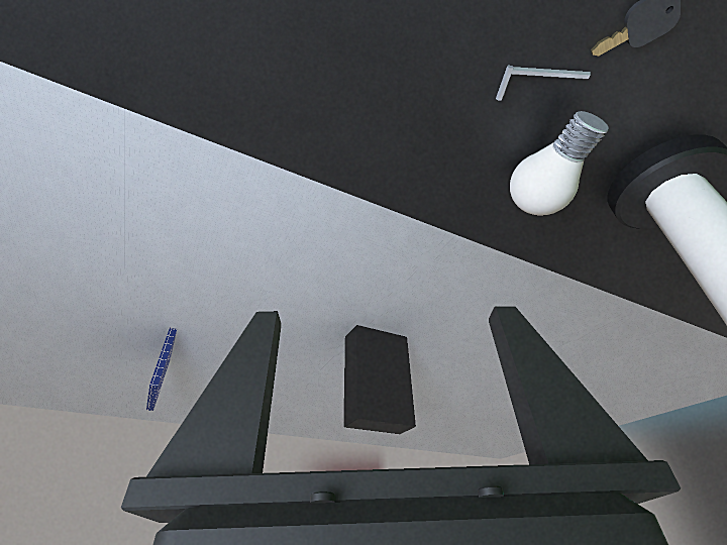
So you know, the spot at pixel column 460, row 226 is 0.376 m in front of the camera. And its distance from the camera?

0.376 m.

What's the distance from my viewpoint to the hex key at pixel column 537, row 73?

0.254 m.

